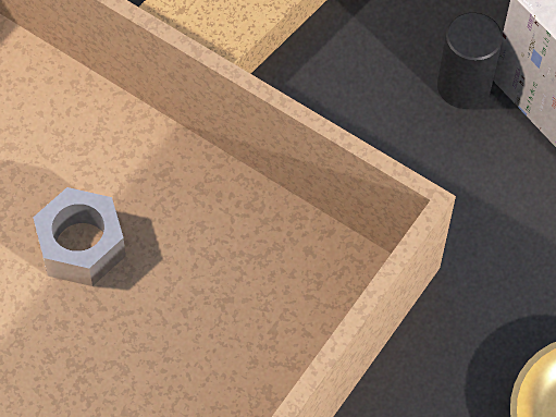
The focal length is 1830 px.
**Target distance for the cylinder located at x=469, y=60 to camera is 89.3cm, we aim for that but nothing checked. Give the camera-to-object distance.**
87.8cm

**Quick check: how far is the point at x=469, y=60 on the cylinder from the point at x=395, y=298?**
13.1cm

